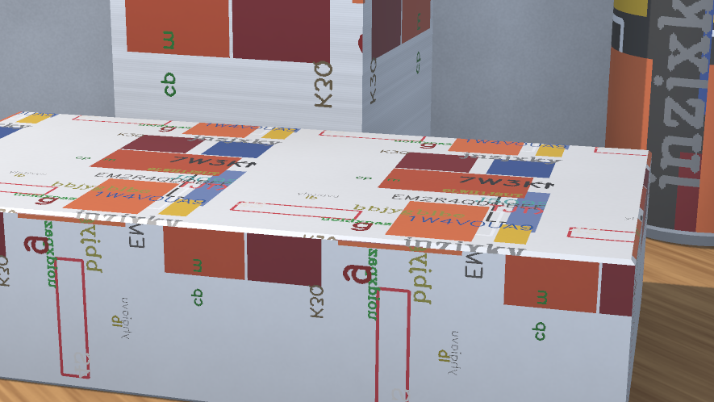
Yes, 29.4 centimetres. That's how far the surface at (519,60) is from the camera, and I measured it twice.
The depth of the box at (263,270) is 17.9 centimetres.
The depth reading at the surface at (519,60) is 29.4 centimetres.
